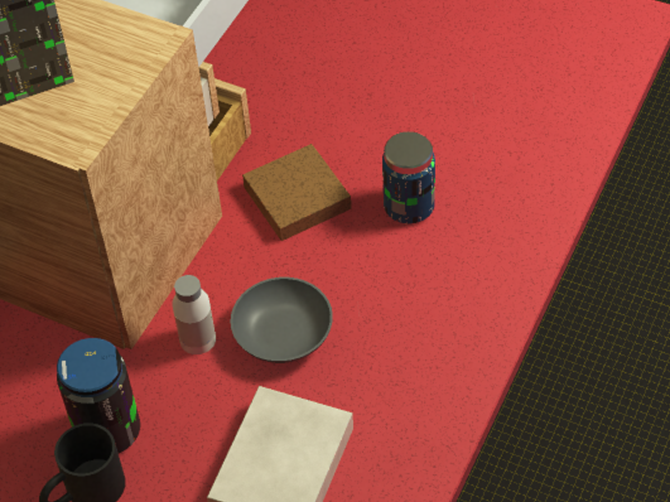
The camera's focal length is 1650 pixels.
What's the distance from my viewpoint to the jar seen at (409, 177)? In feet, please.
~6.6 feet

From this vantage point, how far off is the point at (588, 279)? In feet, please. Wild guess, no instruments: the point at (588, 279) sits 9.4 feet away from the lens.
~9.1 feet

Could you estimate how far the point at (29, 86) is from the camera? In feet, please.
~5.8 feet

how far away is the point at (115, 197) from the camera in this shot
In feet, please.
~5.9 feet

